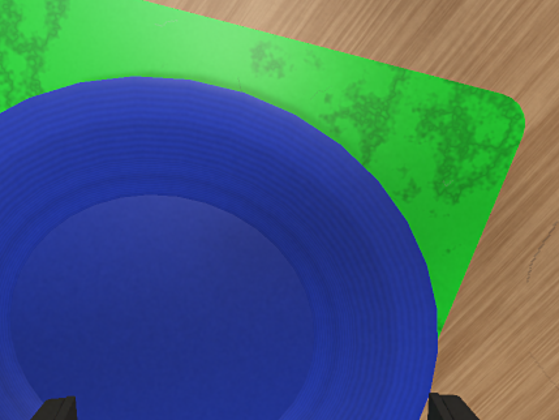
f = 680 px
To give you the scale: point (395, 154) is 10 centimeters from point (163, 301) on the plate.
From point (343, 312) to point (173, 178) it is 7.9 centimeters.
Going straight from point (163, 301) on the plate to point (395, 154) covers 10 centimeters.
